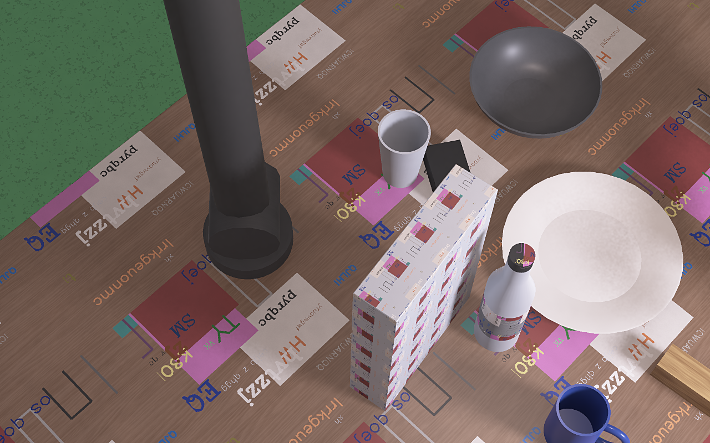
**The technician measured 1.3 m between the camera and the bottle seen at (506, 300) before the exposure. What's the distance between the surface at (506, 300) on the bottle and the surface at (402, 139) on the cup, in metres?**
approx. 0.324 m

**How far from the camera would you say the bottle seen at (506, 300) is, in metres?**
1.3 m

